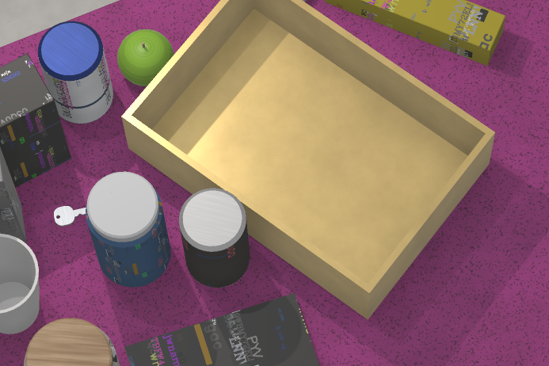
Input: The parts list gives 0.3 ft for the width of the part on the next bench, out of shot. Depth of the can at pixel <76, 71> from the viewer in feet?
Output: 7.3
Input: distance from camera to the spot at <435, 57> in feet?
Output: 7.7
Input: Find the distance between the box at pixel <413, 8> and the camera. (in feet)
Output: 7.6
